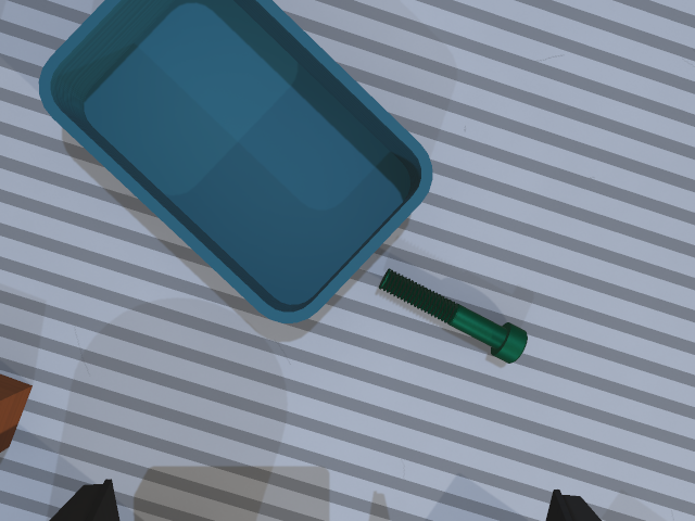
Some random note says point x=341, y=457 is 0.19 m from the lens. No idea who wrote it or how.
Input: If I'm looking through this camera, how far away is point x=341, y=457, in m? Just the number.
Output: 0.25
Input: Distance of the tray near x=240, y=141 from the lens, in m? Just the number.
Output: 0.24
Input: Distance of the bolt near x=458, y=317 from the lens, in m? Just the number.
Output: 0.24
